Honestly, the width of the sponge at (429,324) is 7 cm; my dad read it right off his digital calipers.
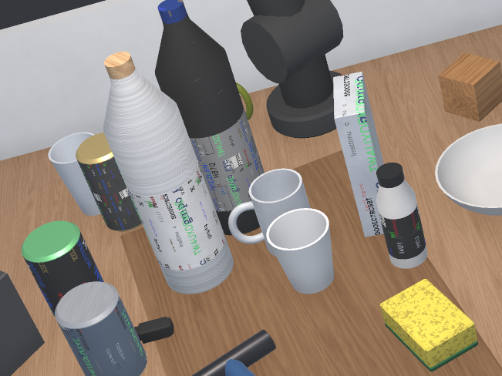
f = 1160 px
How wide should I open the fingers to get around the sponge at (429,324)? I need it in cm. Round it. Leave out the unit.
7

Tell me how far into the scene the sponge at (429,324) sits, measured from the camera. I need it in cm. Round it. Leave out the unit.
127

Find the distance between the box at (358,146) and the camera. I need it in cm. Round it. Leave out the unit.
137

